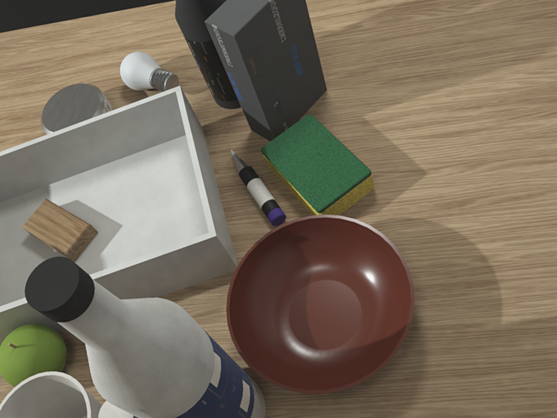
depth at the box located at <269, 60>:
62.3cm
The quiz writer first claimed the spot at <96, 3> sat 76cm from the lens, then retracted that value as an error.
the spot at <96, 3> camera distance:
197.2cm
